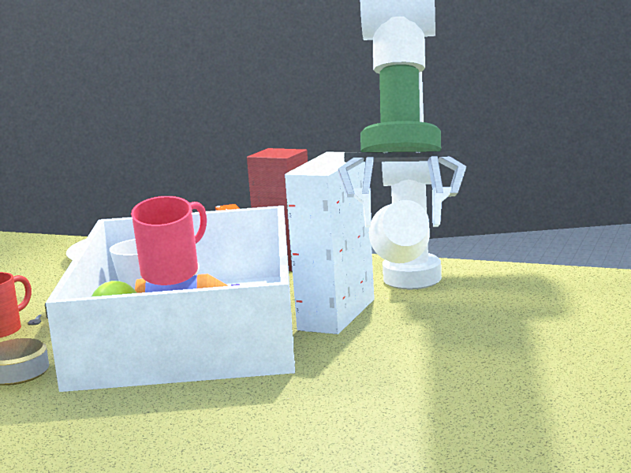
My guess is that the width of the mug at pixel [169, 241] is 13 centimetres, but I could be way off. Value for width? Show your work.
Depth ≈ 138.3 cm
Edges: (136, 240), (199, 240)
Size in pixels = 199 − 136 = 63 px
Focal length ≈ 990 px
True size = depth × size in pixels / focal length = 138.3 × 63 / 990 = 8.8 cm
